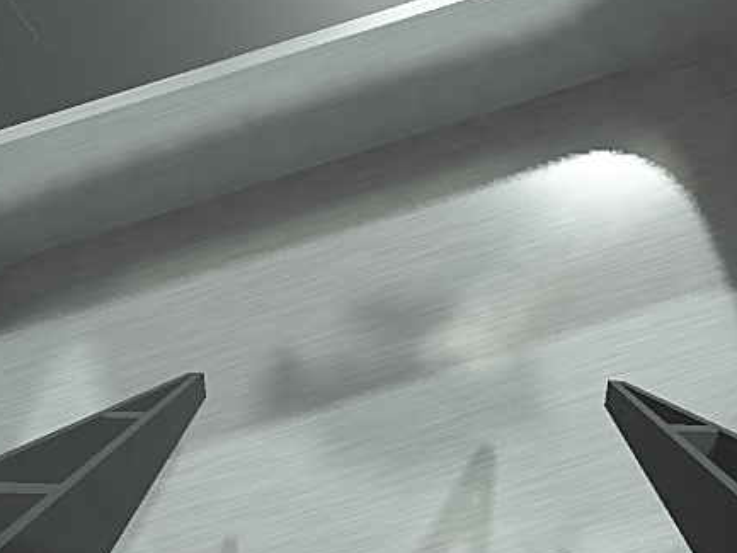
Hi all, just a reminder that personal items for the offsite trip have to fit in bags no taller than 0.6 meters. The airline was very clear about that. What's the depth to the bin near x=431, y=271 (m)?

about 0.141 meters

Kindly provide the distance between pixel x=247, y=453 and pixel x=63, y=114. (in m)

about 0.1 meters

